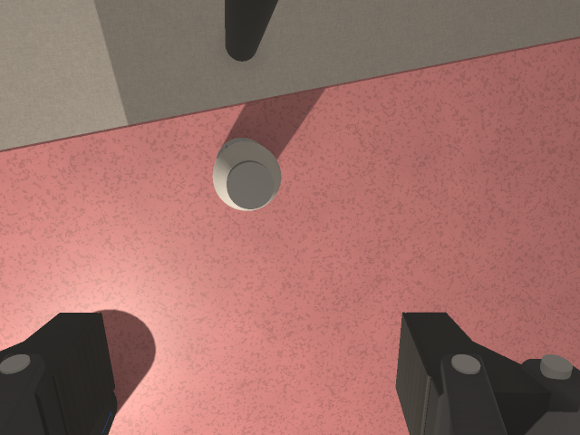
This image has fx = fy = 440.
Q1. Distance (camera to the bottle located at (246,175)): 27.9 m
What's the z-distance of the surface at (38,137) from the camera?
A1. about 121.8cm

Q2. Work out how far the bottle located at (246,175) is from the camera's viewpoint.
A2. I think there's been a mix-up: it looks like 27.9cm, not 27.9 m.

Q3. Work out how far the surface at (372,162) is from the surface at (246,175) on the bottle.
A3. about 19.9cm

